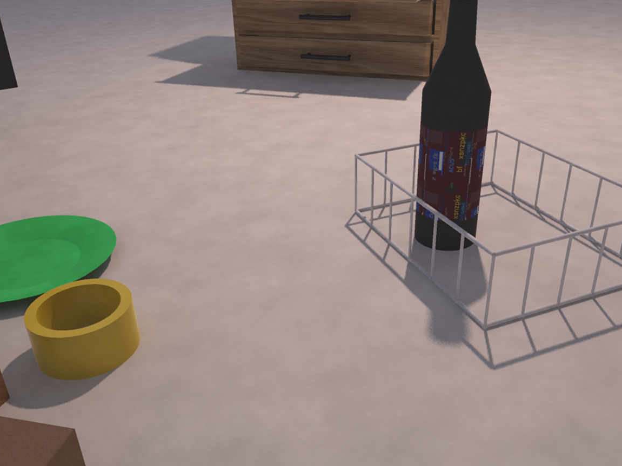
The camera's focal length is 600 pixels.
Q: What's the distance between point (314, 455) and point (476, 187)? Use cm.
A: About 38.1 cm.
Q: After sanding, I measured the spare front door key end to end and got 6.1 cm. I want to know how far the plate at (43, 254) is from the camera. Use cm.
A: It's roughly 74.4 cm from the lens.
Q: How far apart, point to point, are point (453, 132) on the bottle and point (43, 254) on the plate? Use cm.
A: Somewhere around 51.5 cm.
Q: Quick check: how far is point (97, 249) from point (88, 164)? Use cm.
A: roughly 34.6 cm
